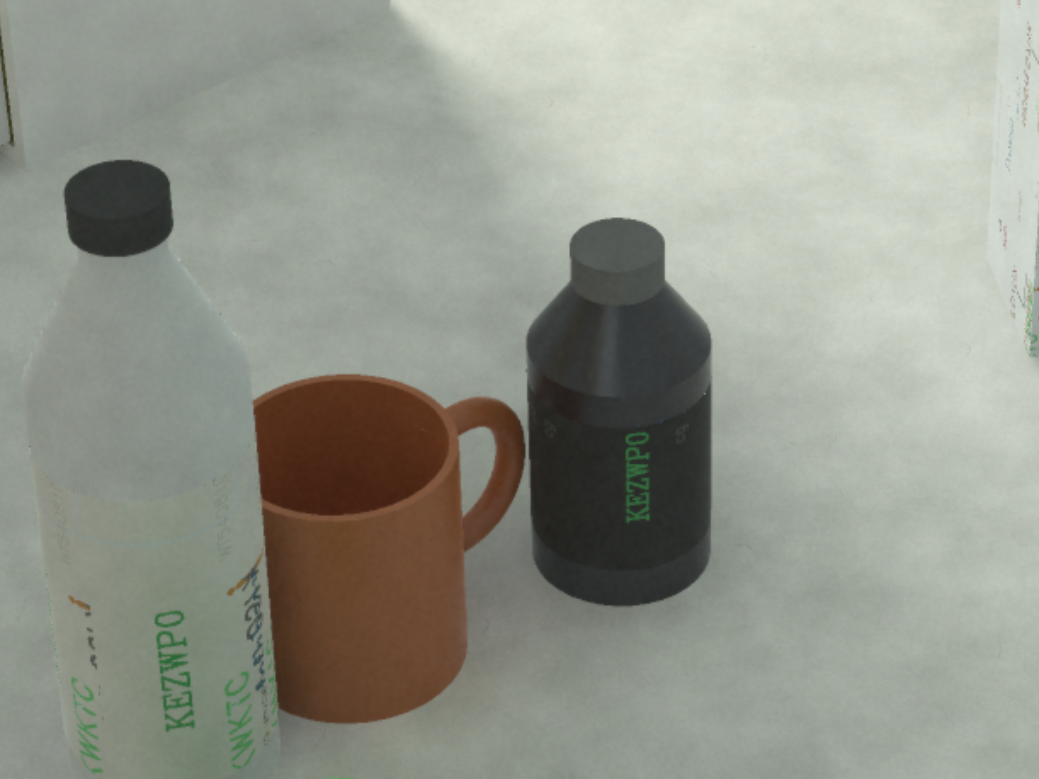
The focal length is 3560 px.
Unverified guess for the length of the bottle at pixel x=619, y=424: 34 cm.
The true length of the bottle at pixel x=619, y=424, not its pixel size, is 13 cm.
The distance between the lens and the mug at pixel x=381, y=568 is 109 cm.
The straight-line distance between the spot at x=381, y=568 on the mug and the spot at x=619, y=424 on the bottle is 9 cm.
